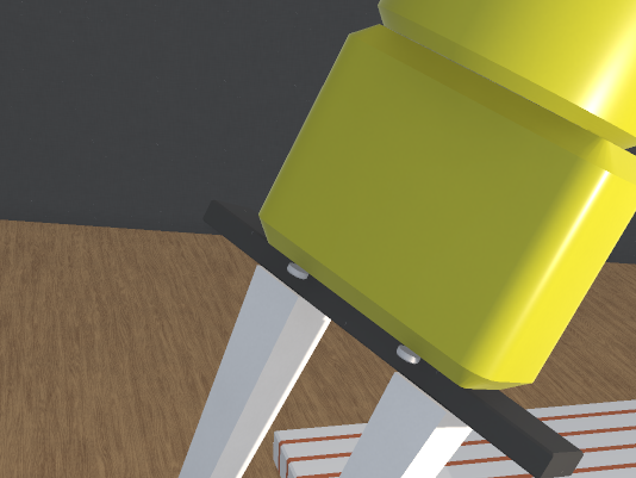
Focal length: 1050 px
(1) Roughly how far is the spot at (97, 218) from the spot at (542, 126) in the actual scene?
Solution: I'd say 160.5 inches.
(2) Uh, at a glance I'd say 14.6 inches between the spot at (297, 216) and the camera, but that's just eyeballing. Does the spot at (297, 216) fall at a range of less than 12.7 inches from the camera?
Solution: yes
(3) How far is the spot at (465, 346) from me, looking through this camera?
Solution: The spot at (465, 346) sits about 7.9 inches away.
